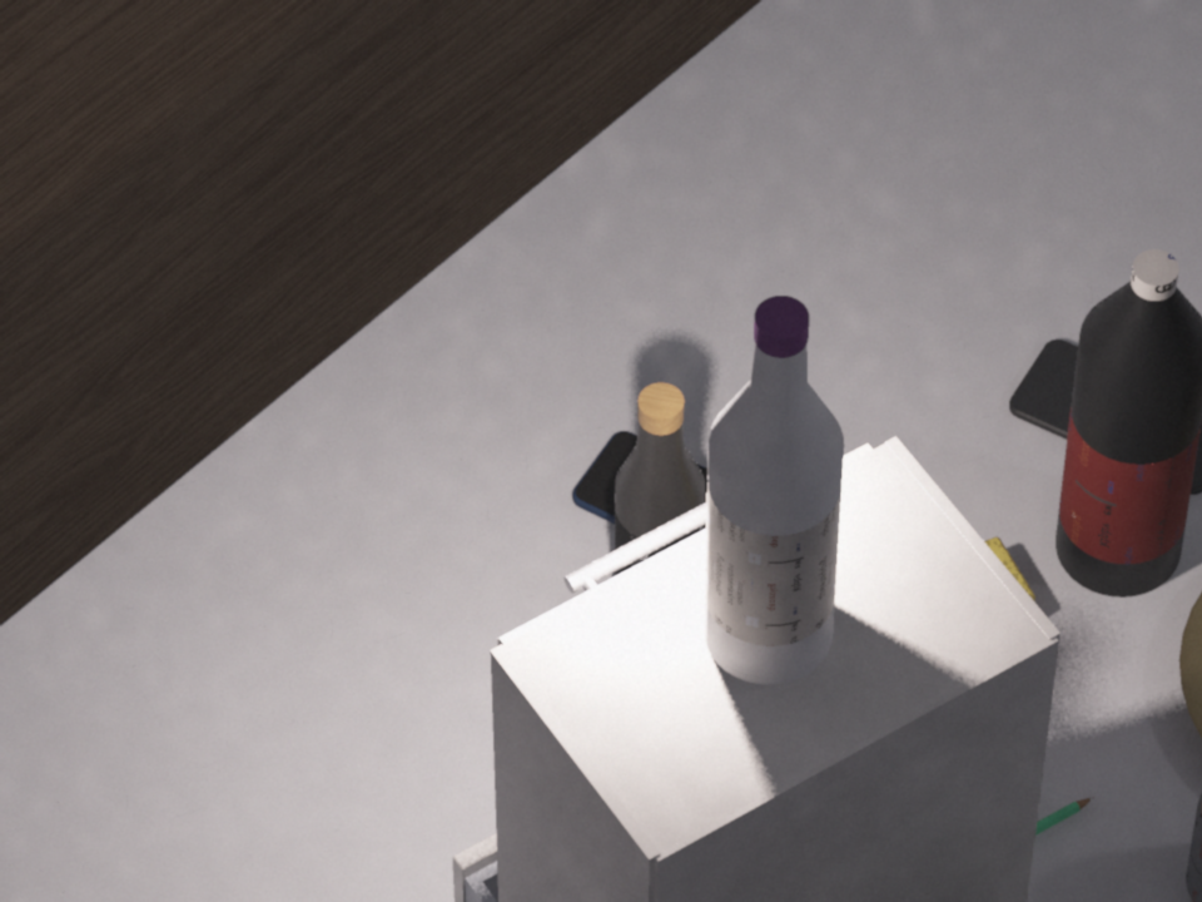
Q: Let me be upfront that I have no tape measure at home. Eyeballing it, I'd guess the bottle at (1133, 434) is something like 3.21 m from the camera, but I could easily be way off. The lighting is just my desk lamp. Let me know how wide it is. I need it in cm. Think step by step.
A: Distance from the camera ≈ 349.4 cm
Edges: (1069, 415), (1198, 431)
Apparent span = √((1198 − 1069)² + (431 − 415)²) = 130 px
Focal length ≈ 5250 px
Physical span = distance from the camera × apparent span / focal length = 349.4 × 130 / 5250 = 8.7 cm
